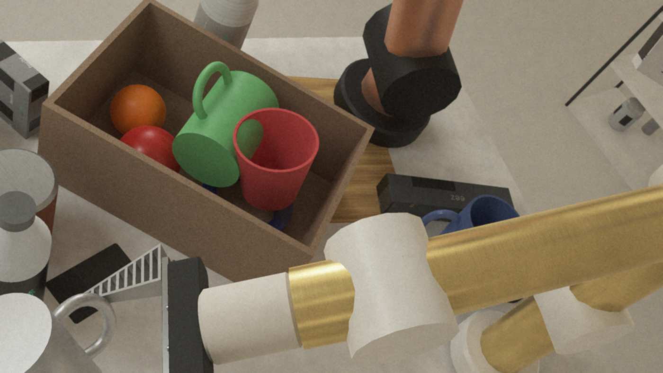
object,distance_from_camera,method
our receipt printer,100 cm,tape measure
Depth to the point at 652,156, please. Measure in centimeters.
That's 251.6 cm.
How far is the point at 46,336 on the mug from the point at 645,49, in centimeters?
~87.5 cm
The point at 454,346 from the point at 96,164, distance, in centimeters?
It comes to 45.1 cm.
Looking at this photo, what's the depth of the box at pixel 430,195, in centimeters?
Maybe 93.5 cm.
